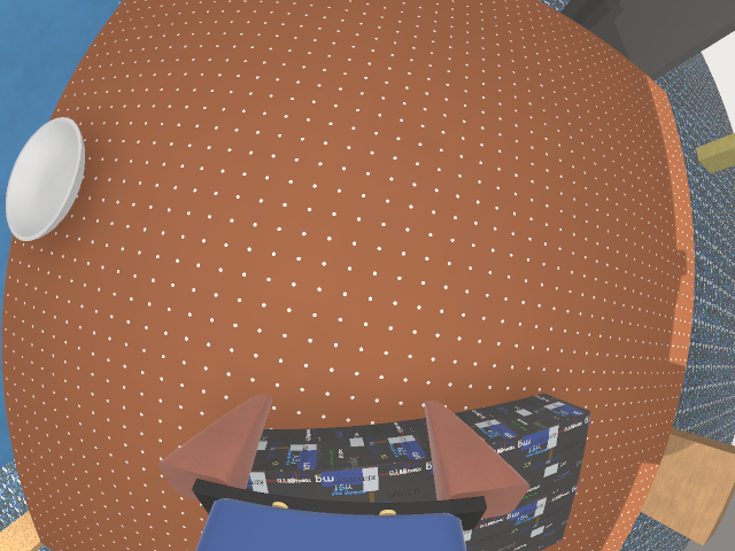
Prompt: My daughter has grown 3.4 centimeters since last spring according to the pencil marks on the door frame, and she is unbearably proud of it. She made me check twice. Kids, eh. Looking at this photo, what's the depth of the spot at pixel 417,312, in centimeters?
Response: About 18.4 cm

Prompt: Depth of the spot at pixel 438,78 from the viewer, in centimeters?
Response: About 19.8 cm

